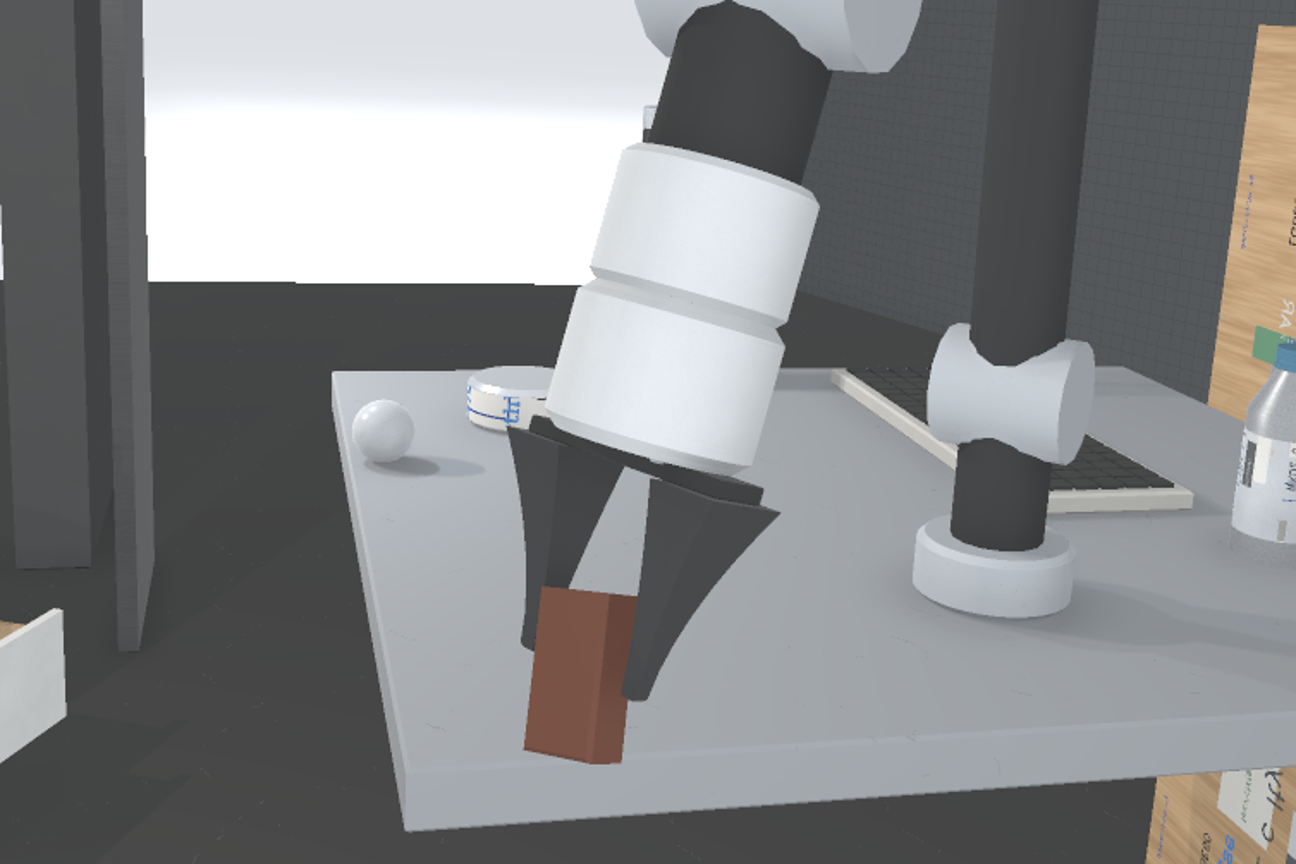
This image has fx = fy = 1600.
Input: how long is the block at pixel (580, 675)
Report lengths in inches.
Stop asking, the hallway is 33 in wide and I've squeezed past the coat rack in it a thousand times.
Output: 2.1
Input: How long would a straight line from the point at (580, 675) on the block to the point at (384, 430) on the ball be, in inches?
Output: 23.4
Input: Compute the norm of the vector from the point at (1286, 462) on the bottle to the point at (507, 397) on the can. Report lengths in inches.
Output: 20.9
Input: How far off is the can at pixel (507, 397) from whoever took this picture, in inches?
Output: 46.2
